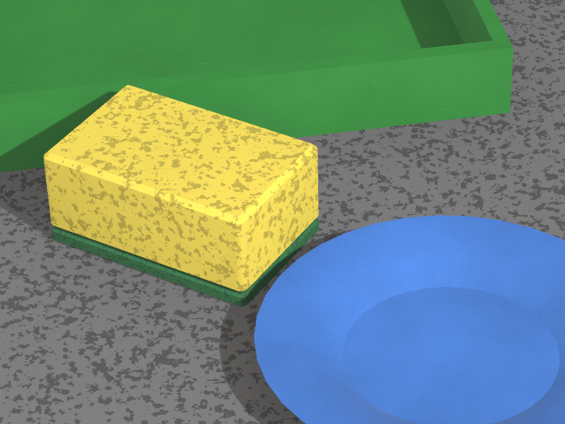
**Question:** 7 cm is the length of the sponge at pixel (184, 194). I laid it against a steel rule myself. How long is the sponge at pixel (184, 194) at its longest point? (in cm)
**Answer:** 7 cm.

